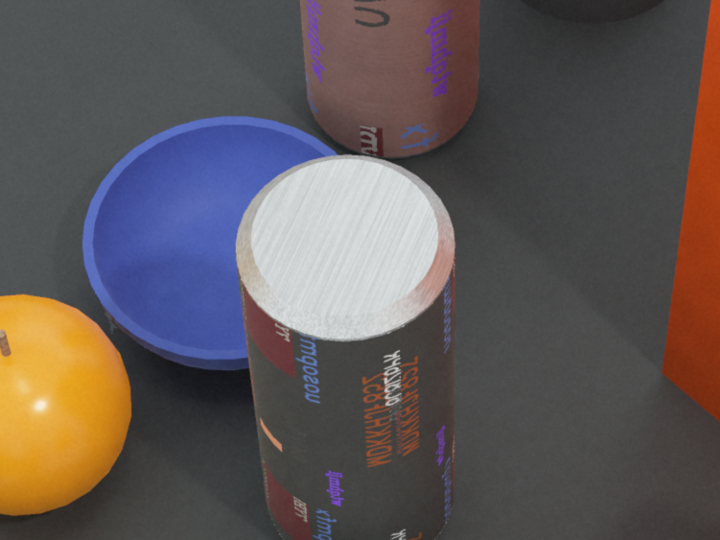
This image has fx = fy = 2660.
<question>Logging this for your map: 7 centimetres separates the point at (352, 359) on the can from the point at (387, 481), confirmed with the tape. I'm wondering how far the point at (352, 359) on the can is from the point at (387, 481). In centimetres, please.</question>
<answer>7 centimetres</answer>
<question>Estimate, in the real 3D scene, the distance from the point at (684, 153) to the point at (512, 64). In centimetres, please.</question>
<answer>6.7 centimetres</answer>
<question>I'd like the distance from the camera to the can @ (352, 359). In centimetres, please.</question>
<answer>68.4 centimetres</answer>
